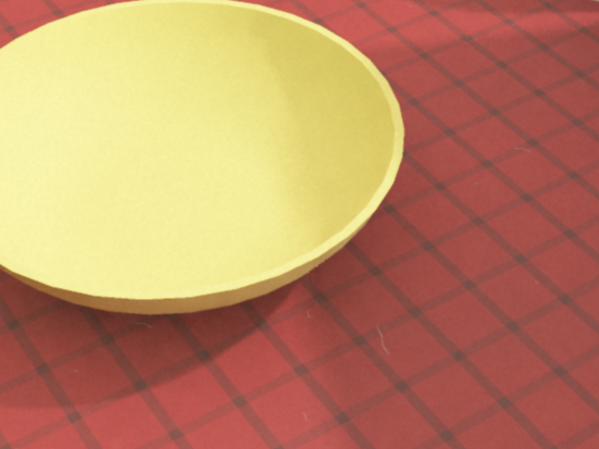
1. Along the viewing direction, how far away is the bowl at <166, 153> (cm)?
46.6 centimeters
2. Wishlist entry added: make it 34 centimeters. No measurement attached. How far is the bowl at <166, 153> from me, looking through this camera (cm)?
46.6 centimeters
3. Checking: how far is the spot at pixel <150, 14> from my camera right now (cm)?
47.7 centimeters
